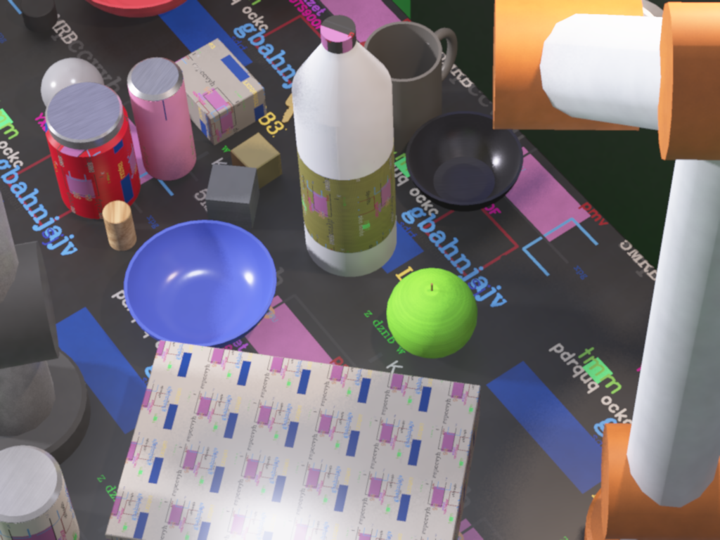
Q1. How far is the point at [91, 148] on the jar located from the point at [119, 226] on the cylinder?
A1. 8 centimetres.

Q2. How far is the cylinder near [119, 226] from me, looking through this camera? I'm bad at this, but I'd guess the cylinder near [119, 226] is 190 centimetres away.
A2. 202 centimetres.

